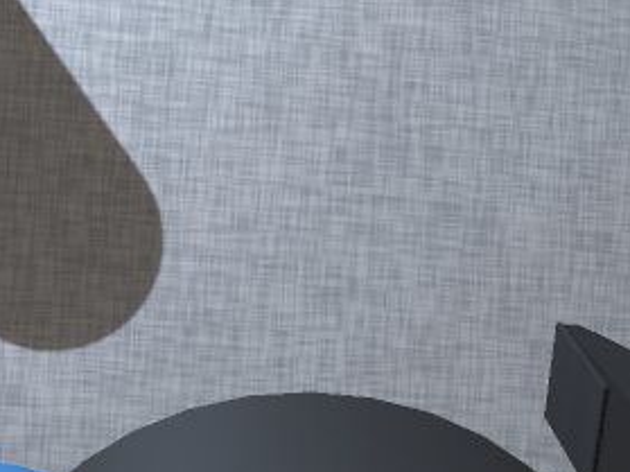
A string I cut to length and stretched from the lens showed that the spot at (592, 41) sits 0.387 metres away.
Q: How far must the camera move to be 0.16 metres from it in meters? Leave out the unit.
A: 0.227
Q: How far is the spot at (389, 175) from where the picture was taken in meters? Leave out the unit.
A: 0.371
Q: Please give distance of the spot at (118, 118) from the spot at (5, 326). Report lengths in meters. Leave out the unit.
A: 0.078
